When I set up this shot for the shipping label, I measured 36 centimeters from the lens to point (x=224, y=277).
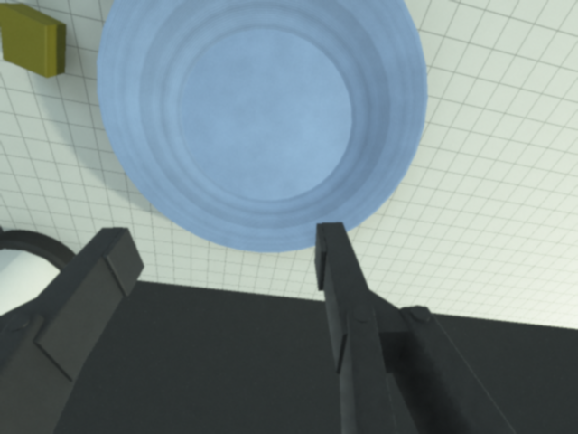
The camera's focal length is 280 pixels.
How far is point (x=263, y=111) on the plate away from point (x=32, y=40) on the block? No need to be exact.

about 16 centimeters

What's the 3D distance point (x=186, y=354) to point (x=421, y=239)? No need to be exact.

about 234 centimeters

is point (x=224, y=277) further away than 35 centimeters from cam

yes

